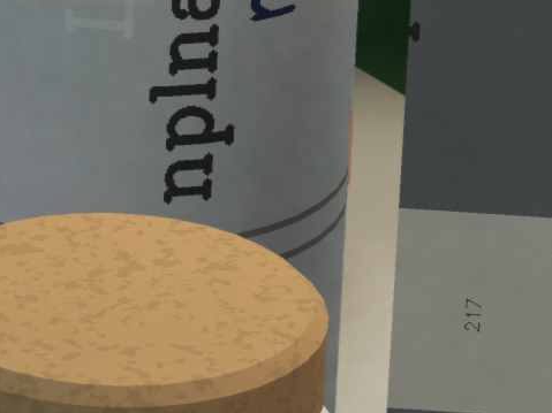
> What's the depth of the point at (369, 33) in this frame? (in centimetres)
Depth: 118.3 cm.
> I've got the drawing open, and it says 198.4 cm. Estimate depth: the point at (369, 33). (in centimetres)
The stated value is 198.4 cm.
